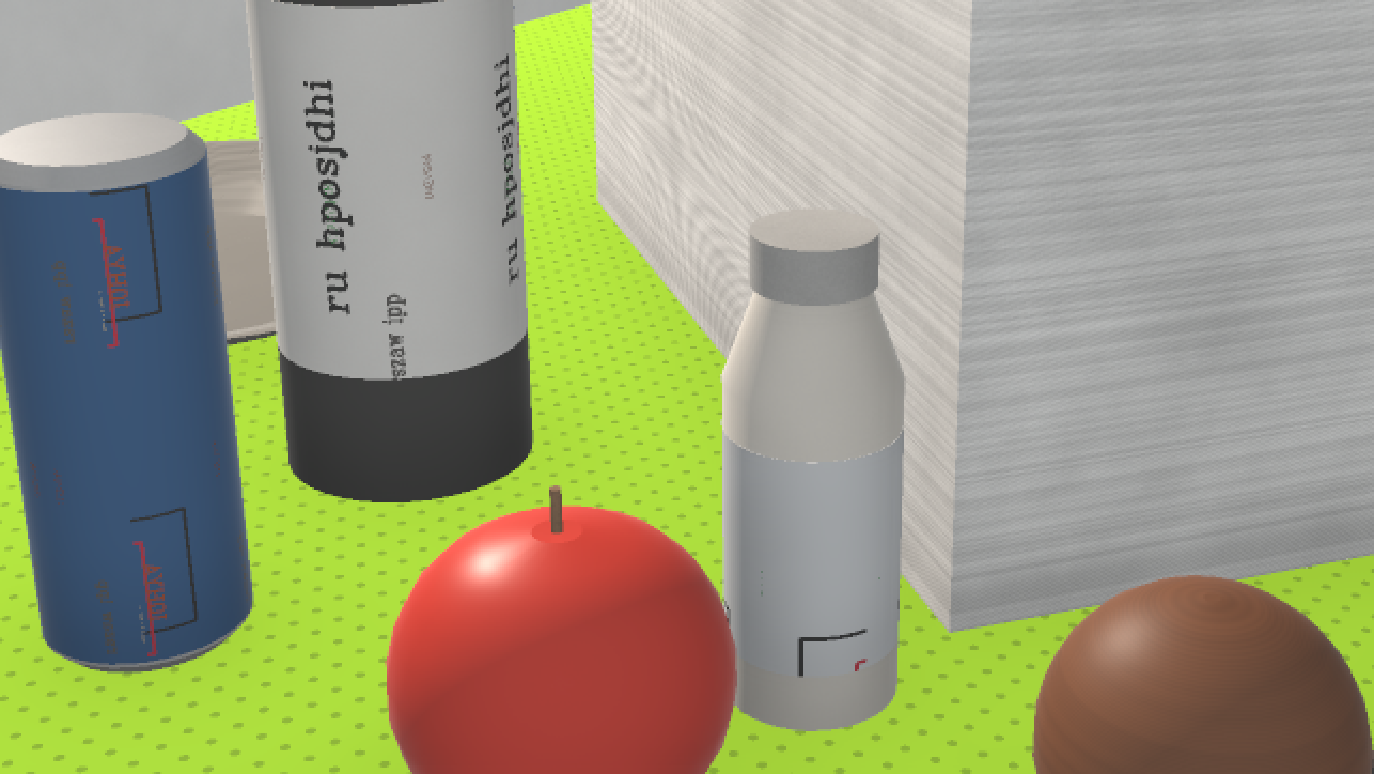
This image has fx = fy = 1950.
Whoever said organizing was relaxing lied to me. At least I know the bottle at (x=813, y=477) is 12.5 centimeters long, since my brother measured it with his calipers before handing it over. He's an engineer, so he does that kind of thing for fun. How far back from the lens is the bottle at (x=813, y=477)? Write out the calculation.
Real size = 12.5 cm (from the question)
Edge pixels: (813, 210), (813, 730)
Size in the image = 730 - 210 = 520 px
Depth = focal length * real size / size in the image = 1950 * 12.5 / 520 = 46.9 cm
